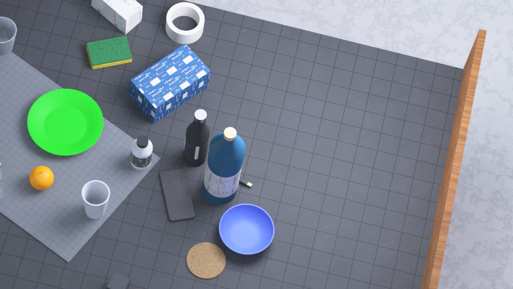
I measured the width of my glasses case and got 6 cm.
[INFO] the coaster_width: 10 cm
